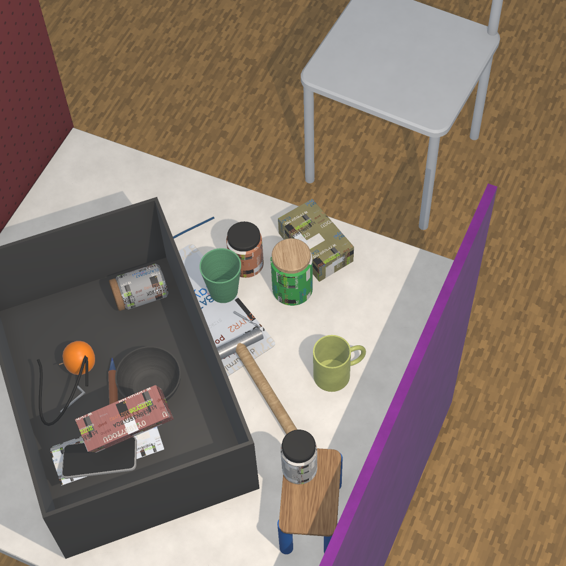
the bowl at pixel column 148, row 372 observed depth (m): 2.48
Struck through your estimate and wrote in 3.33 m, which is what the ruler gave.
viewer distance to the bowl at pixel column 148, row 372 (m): 3.33
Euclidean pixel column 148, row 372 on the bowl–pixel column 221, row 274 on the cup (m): 0.37
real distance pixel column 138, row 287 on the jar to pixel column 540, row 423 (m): 1.66
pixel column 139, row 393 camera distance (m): 2.91
